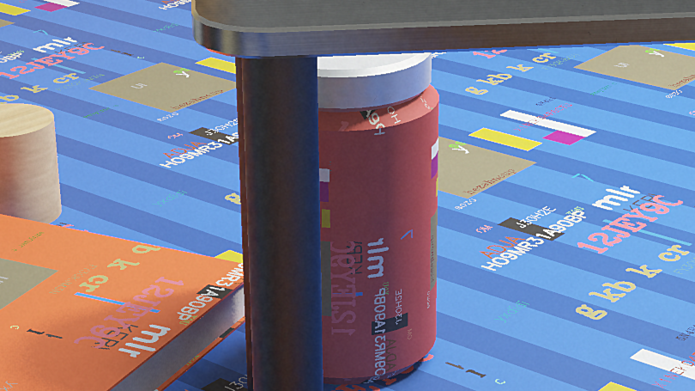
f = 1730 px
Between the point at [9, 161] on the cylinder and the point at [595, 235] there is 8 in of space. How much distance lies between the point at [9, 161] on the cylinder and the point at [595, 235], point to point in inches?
From what you told me, 8 in.

